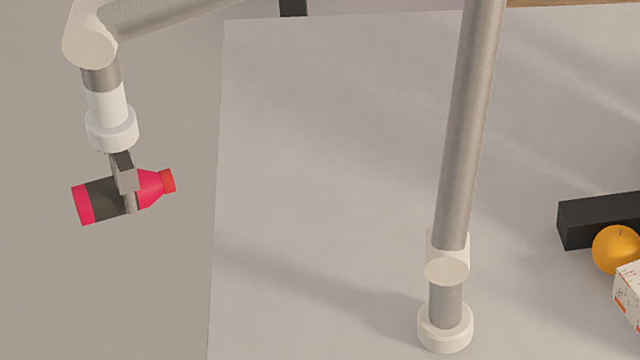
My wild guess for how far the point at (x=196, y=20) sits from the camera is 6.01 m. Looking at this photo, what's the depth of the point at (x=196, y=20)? It's roughly 3.42 m from the lens.
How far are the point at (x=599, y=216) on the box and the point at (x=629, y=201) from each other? Close to 0.05 m.
